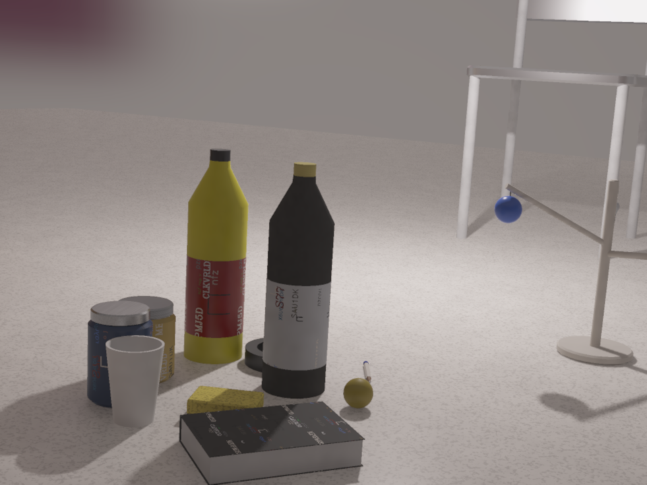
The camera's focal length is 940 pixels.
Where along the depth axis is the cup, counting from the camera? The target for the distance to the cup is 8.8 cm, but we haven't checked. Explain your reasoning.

Physical size ≈ 11.2 cm
Edges: (135, 335), (135, 426)
Size in pixels = 426 − 335 = 91 px
Depth = focal length × physical size / size in pixels = 940 × 11.2 / 91 = 115.7 cm
